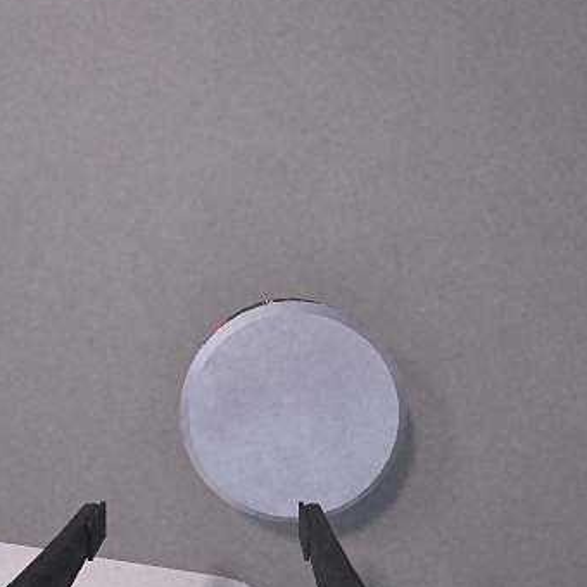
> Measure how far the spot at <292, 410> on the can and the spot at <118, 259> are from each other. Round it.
Roughly 10 cm.
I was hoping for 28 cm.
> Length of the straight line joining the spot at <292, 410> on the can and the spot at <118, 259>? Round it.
About 10 cm.
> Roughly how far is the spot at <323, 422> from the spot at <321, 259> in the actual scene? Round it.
They're about 7 cm apart.
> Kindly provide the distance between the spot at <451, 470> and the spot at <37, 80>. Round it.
Somewhere around 24 cm.
